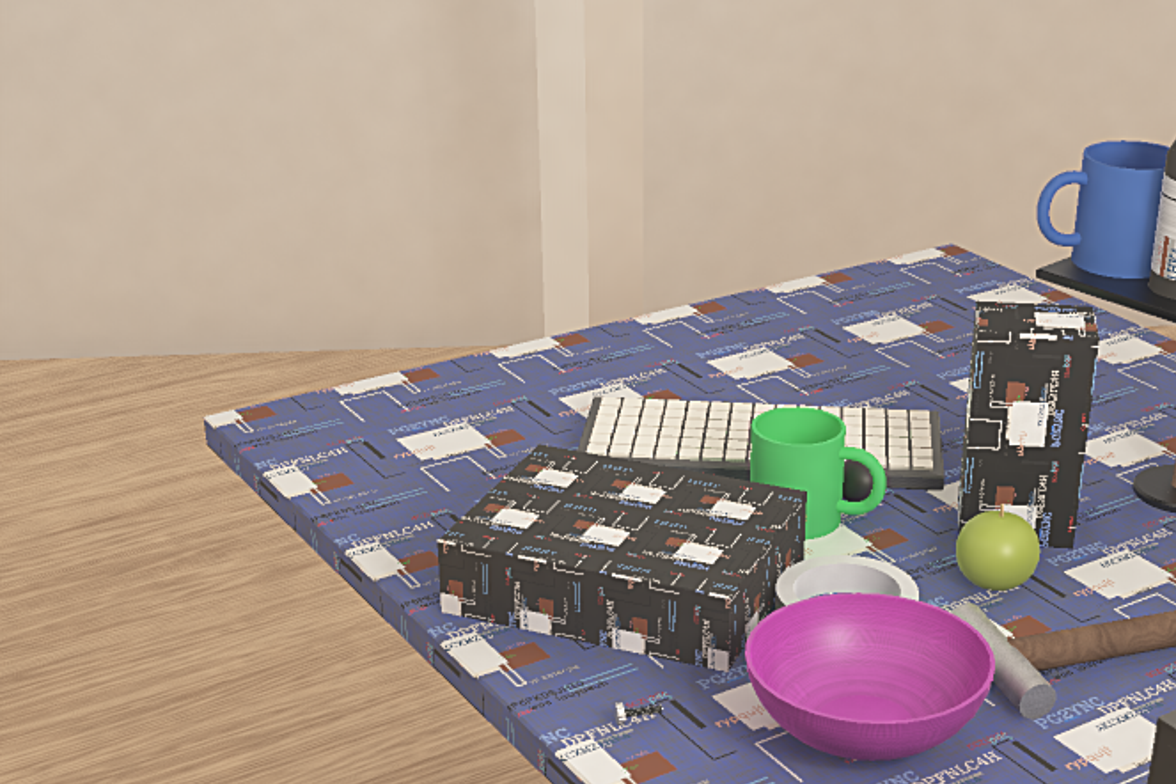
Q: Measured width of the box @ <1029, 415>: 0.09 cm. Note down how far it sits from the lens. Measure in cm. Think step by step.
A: 0.09 cm can't be right, so I'll go by the picture.
Physical size ≈ 9.0 cm
Edges: (965, 417), (1087, 428)
Apparent size = √((1087 − 965)² + (428 − 417)²) = 122 px
Focal length ≈ 1890 px
Distance = focal length × physical size / apparent size = 1890 × 9.0 / 122 = 139.4 cm
